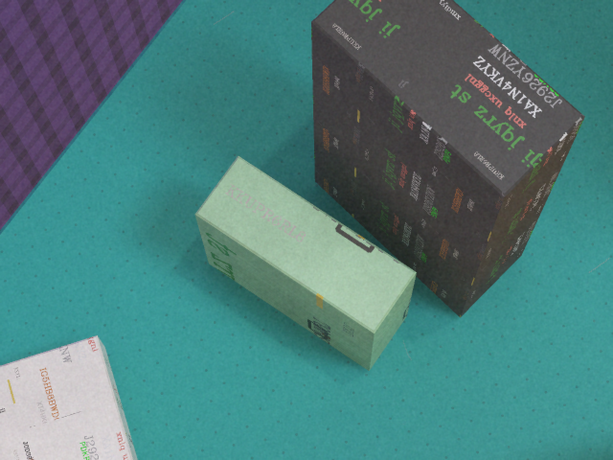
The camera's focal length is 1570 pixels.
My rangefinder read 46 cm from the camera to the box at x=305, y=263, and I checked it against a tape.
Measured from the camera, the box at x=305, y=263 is 46 cm away.
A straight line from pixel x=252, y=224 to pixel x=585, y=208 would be 12.5 cm long.
